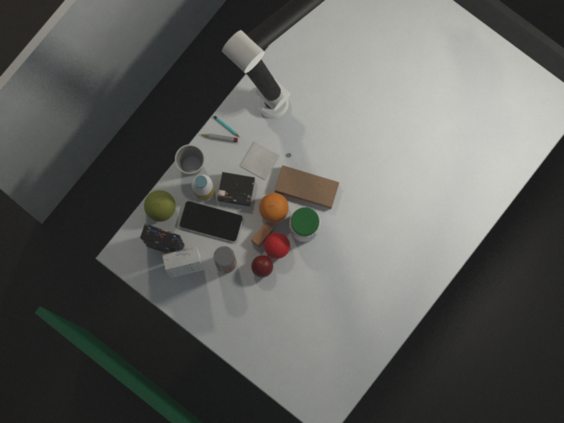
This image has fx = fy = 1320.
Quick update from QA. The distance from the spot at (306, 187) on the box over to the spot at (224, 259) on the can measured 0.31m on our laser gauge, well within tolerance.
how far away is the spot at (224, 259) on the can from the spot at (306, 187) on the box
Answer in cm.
I get 31 cm.

